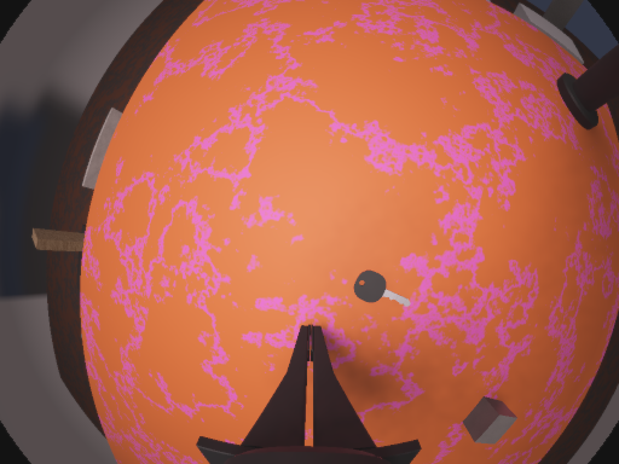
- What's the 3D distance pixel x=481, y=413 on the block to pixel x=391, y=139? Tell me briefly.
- Going straight from pixel x=481, y=413 on the block to pixel x=391, y=139 covers 267 millimetres.
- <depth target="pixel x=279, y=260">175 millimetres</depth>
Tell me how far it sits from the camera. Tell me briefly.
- Measured from the camera, pixel x=279, y=260 is 175 millimetres away.
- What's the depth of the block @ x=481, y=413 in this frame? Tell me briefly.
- Relative to the camera, the block @ x=481, y=413 sits at a depth of 115 millimetres.
